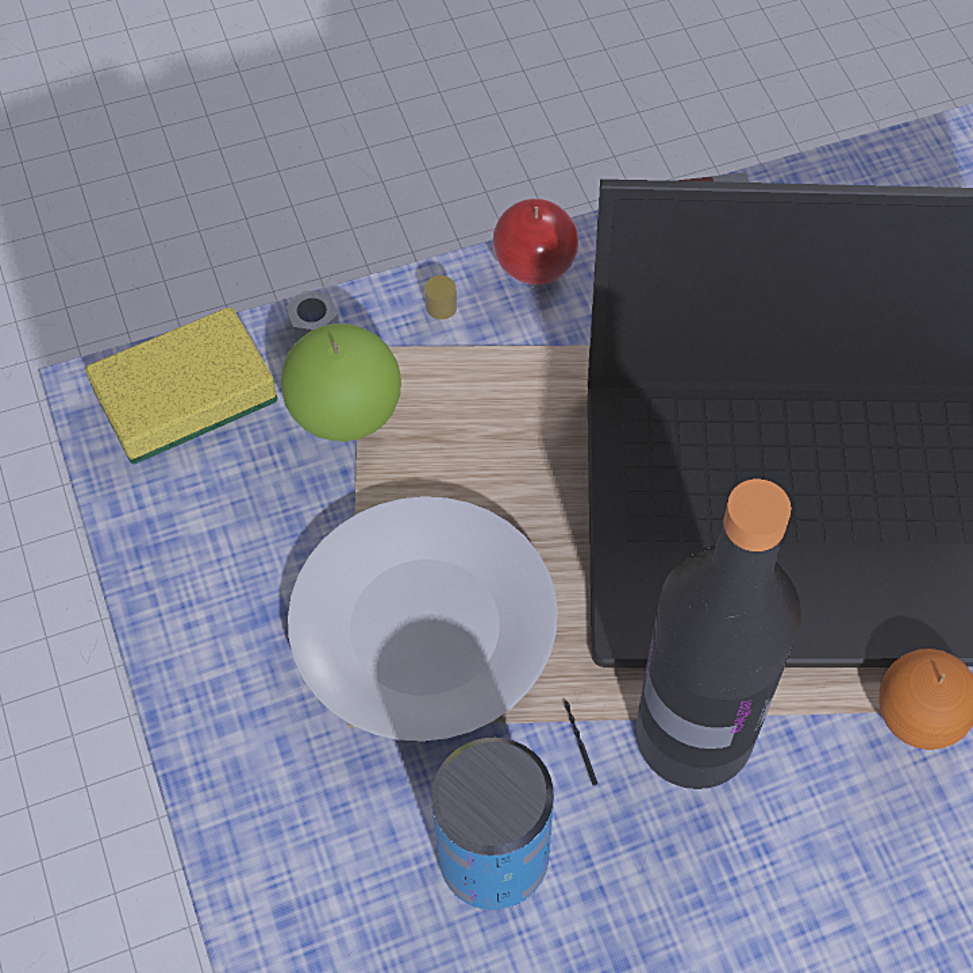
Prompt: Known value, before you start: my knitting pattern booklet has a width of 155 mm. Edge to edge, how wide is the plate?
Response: 167 mm

